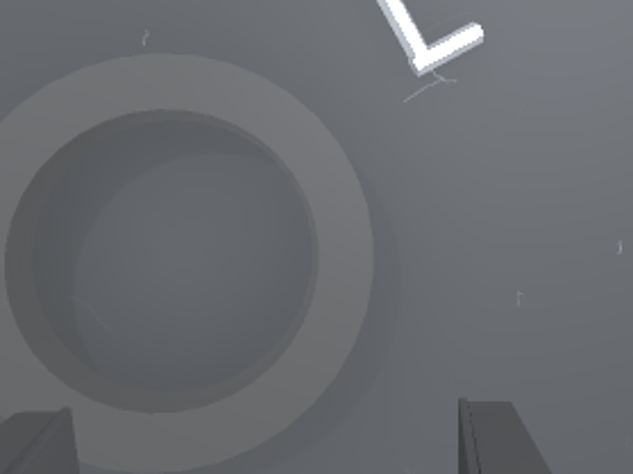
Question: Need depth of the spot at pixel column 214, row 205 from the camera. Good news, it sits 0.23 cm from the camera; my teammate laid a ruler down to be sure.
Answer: It looks closer to 0.227 m, so I'd double-check that 0.23 cm.

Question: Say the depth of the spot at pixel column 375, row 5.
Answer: About 0.229 m.

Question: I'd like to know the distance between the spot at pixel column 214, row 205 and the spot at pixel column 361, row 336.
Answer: About 0.057 m.

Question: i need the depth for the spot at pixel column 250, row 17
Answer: About 0.226 m.

